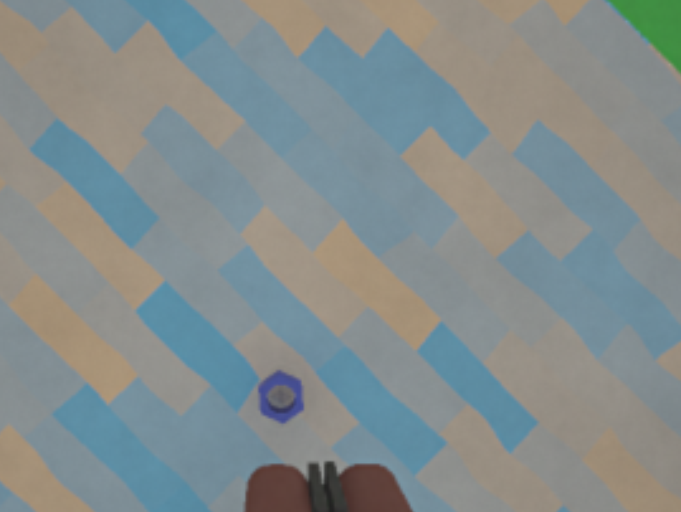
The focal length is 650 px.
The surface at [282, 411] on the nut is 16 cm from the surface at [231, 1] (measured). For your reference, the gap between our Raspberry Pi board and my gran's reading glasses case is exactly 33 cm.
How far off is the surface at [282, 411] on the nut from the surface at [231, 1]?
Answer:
16 cm
